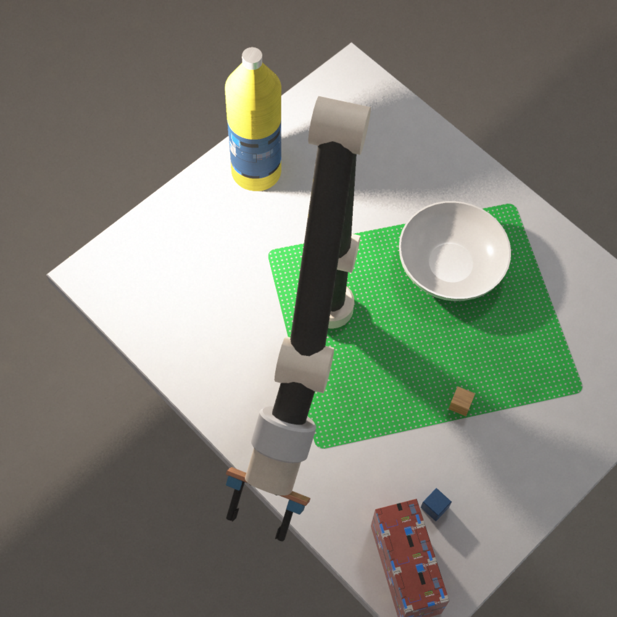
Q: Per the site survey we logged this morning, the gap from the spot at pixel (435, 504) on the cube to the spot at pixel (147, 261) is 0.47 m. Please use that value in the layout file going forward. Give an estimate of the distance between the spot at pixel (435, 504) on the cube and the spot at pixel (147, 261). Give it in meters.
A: 0.47
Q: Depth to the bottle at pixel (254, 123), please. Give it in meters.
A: 1.32
